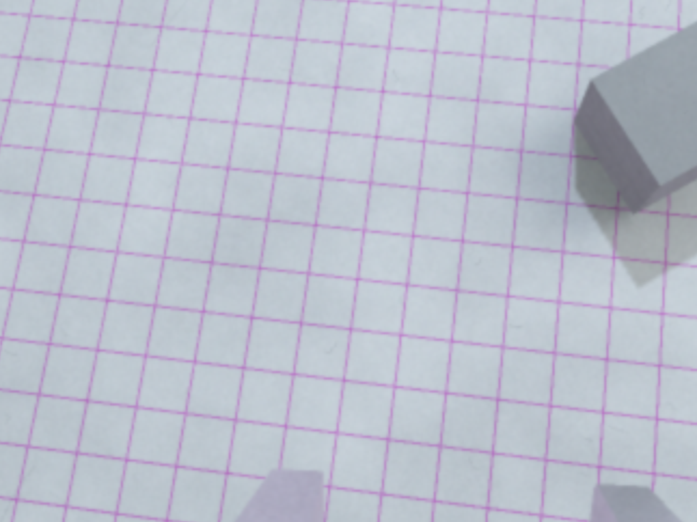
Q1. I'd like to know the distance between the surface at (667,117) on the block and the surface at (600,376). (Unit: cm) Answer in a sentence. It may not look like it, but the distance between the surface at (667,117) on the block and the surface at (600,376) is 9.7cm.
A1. In the real scene, the surface at (667,117) on the block and the surface at (600,376) are separated by 9.7 centimetres, point to point.

